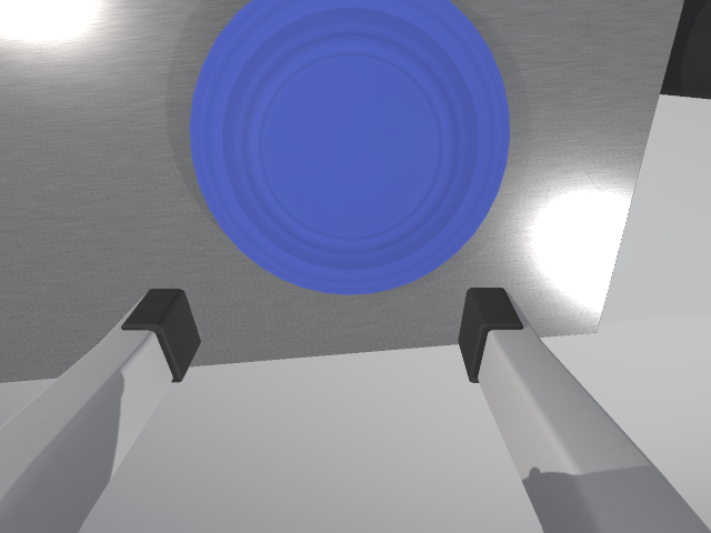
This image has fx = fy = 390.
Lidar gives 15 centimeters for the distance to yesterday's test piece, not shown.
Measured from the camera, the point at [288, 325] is 42.8 centimeters away.
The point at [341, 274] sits 38.1 centimeters from the camera.
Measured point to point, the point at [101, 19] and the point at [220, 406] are 126 centimeters apart.
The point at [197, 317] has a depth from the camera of 41.9 centimeters.
